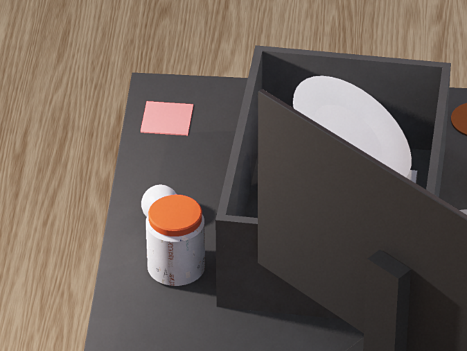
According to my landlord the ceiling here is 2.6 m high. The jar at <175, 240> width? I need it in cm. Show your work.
Depth ~ 350.7 cm
Edge pixels: (147, 240), (204, 240)
Size in pixels = 204 - 147 = 57 px
Focal length ~ 2430 px
Real size = depth * size in pixels / focal length = 350.7 * 57 / 2430 = 8.2 cm
